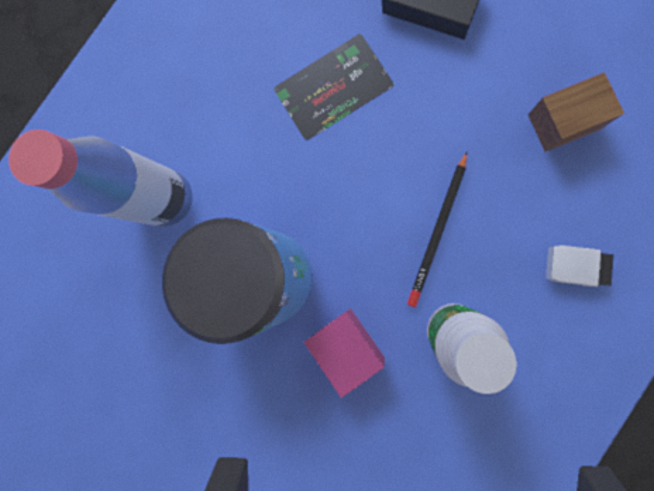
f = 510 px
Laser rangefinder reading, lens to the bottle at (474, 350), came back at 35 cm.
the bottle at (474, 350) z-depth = 35 cm
